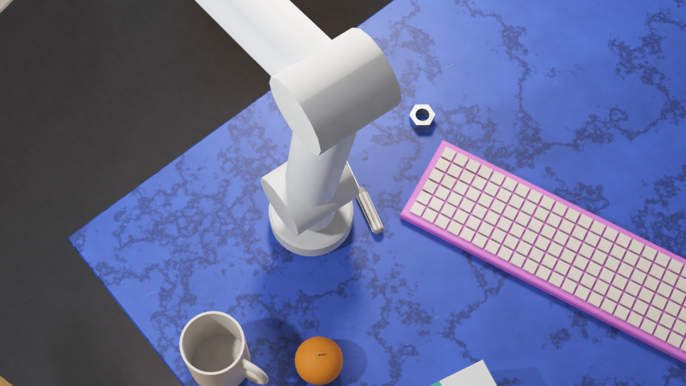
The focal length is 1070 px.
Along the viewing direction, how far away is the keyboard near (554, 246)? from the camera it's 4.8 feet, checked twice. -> 4.8 feet.
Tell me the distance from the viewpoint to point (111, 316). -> Approx. 7.4 feet.
